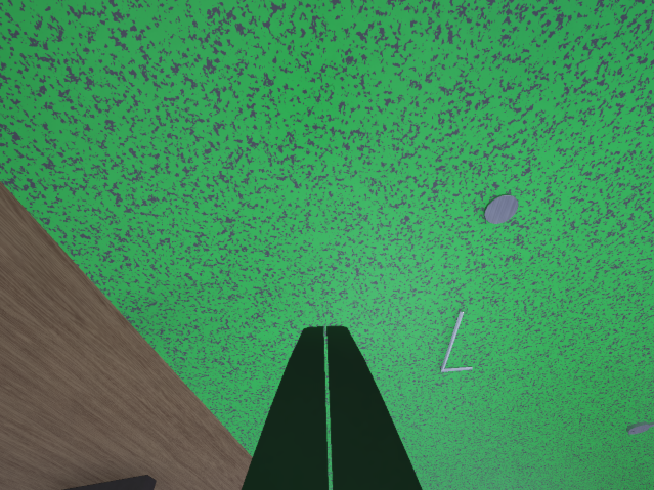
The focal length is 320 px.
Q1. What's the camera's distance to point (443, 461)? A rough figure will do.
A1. 43 cm

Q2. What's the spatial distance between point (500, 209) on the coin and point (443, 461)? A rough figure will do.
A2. 40 cm

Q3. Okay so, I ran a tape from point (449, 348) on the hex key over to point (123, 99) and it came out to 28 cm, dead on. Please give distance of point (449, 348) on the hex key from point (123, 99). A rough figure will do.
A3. 28 cm

